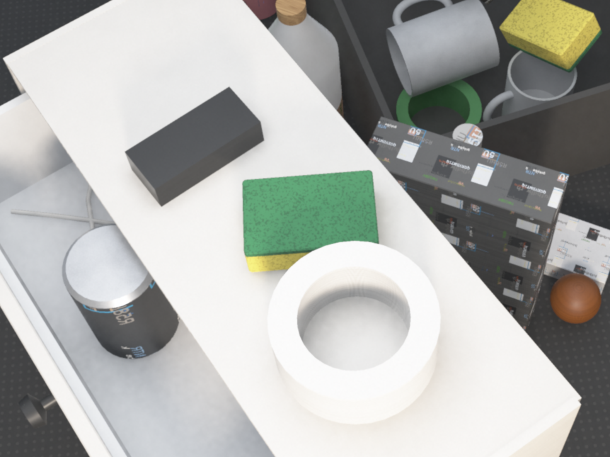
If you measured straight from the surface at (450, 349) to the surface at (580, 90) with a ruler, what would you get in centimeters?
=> 72.9
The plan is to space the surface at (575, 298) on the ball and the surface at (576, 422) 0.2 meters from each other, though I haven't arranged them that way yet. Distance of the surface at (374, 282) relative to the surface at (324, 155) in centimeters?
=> 13.2
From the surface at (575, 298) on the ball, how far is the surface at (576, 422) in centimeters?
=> 13.6
